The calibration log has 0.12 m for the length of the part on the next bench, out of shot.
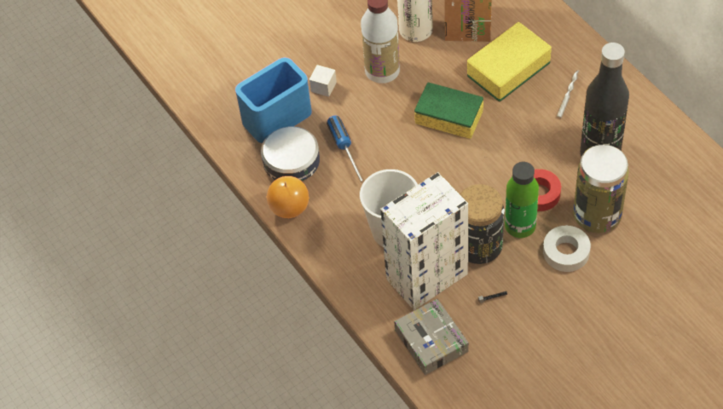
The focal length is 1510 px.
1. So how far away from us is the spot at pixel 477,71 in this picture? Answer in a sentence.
Measured from the camera, the spot at pixel 477,71 is 2.29 m away.
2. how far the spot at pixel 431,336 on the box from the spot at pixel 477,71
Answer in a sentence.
The straight-line distance between the spot at pixel 431,336 on the box and the spot at pixel 477,71 is 0.46 m.
